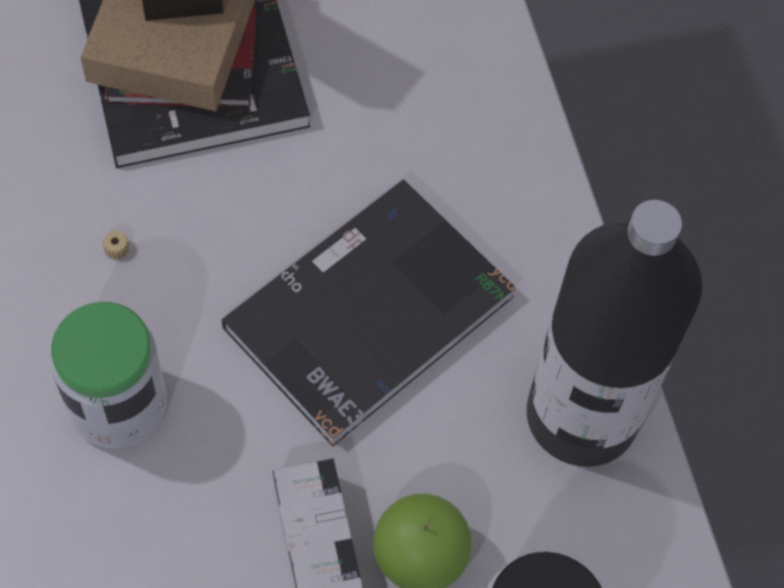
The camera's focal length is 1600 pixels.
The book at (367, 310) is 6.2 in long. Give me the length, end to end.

6.2 in.

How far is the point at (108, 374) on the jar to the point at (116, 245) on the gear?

~5.8 in.

